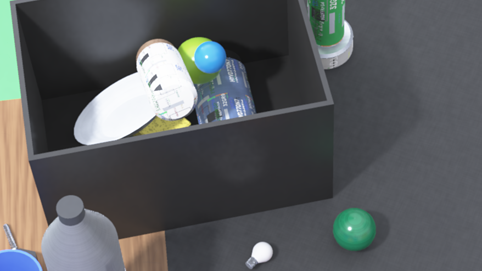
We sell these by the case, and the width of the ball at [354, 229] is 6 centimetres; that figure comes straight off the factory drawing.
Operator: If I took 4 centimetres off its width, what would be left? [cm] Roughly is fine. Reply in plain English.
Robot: That comes to 2 centimetres.
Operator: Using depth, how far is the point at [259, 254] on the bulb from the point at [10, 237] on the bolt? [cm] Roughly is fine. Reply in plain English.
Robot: It comes to 37 centimetres.
